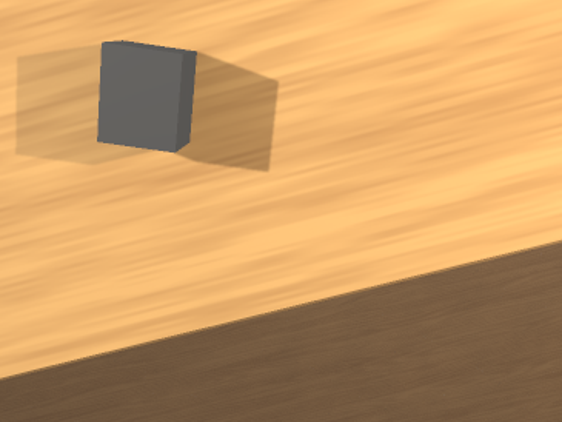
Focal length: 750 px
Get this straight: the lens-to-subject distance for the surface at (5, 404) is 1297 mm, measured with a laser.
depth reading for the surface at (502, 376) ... 1202 mm
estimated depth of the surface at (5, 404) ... 1297 mm
